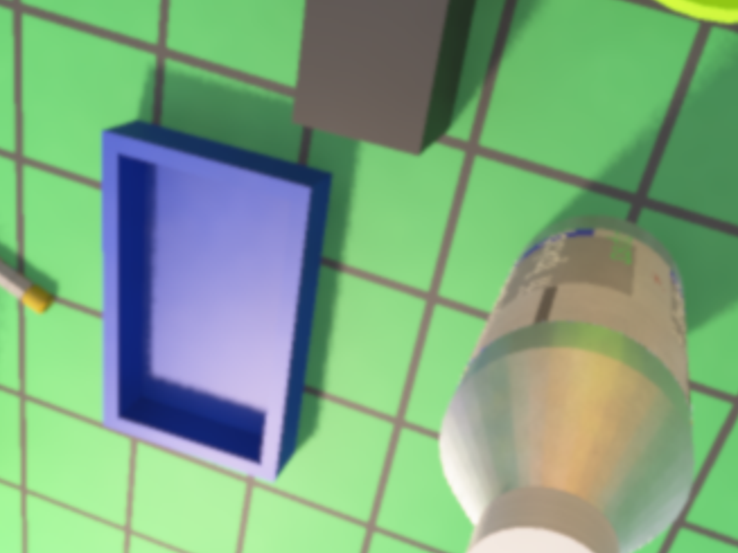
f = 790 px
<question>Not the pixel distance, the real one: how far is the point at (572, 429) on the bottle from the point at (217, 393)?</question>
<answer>8.2in</answer>
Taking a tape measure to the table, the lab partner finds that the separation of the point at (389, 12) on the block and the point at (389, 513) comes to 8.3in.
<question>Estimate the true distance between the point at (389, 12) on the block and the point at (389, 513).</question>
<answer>8.3in</answer>
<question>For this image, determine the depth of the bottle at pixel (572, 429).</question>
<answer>6.4in</answer>
